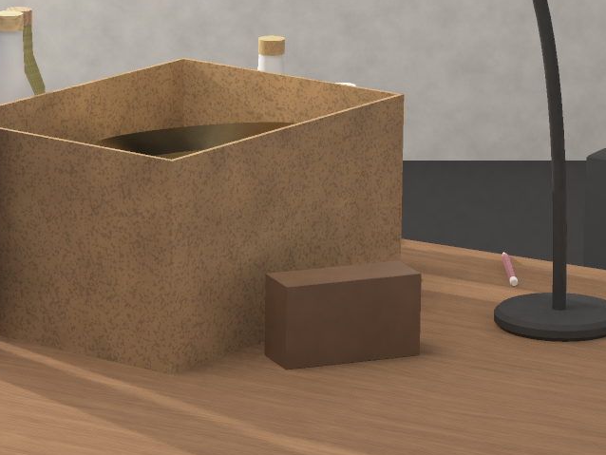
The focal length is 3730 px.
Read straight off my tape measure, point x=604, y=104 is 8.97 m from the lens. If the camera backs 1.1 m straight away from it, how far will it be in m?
That would be 10.07 m.
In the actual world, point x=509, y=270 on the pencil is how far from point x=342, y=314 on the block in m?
Straight line: 0.48 m.
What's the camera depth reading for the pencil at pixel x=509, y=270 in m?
4.98 m from the camera.
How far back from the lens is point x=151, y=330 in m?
That's 4.53 m.
